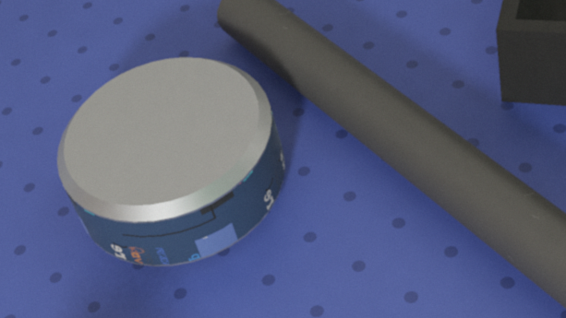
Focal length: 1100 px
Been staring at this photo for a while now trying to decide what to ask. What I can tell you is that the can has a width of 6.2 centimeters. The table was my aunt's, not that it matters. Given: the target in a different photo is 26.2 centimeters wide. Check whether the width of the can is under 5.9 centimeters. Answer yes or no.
No

